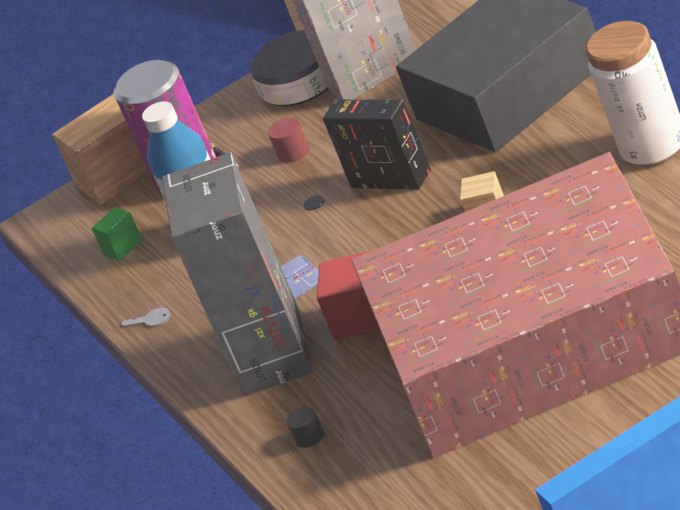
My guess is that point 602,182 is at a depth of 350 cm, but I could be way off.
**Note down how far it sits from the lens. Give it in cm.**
341

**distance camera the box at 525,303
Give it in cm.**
331

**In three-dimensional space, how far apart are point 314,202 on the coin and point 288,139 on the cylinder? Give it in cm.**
8

